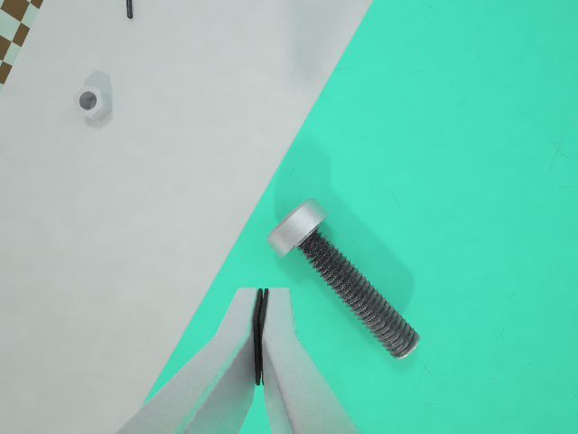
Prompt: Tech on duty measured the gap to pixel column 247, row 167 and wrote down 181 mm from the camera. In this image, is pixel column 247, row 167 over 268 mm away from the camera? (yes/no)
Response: No

